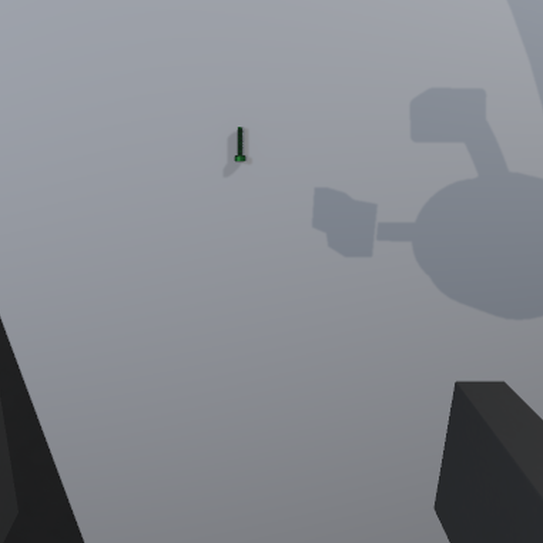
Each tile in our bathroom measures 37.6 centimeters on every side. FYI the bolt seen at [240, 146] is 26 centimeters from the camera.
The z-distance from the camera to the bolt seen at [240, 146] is 26 centimeters.
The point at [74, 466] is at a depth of 33.2 centimeters.
